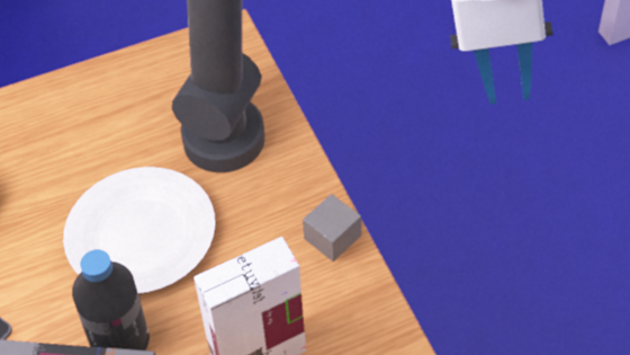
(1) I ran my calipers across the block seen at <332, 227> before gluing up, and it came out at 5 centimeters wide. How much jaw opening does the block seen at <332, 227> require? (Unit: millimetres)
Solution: 50 mm
